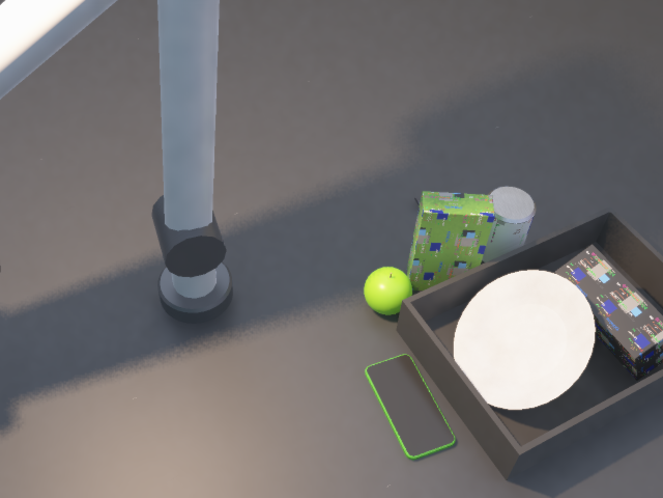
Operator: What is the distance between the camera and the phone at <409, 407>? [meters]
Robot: 1.106
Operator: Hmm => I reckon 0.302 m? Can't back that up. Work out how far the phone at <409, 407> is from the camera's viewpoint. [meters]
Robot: 1.106
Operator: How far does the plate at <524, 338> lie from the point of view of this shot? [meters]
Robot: 1.137
